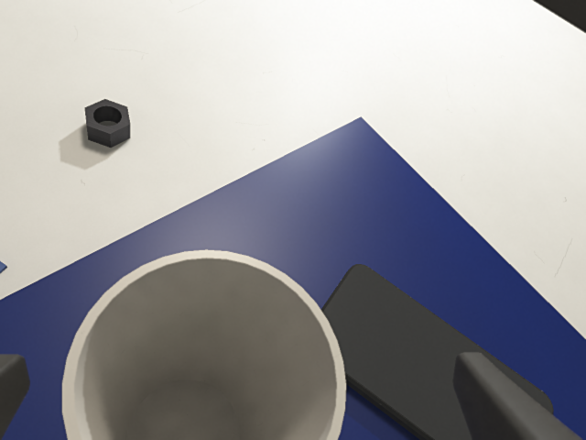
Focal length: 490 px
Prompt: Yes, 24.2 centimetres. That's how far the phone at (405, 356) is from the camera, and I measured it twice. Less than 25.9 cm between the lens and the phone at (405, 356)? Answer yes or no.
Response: Yes.

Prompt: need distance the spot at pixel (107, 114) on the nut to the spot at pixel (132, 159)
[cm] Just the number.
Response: 3.1

